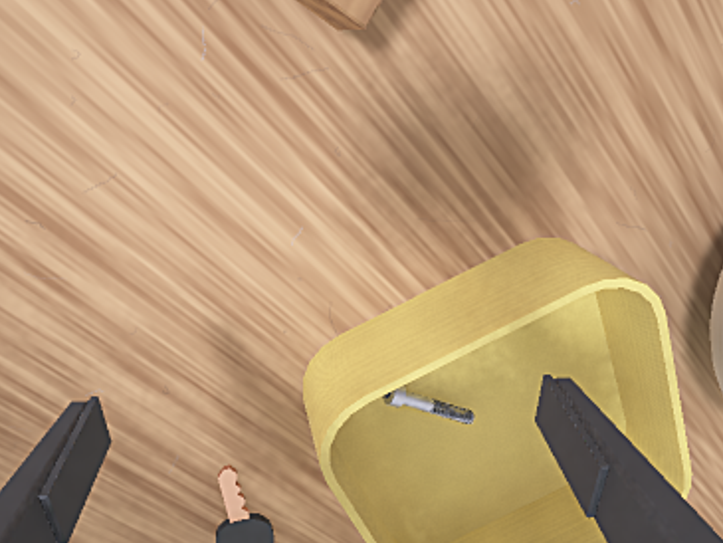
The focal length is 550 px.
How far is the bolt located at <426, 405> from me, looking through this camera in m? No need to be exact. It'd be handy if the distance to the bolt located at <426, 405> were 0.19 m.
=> Approximately 0.18 m.
